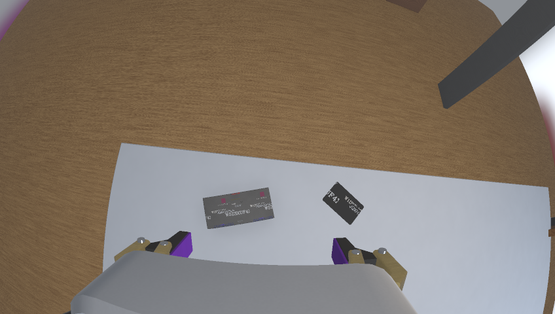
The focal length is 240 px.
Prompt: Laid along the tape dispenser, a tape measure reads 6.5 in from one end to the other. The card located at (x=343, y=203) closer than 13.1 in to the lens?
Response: no

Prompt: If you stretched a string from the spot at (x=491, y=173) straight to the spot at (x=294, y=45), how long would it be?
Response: 86.1 in

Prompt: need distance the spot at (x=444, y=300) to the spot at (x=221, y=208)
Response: 24.6 in

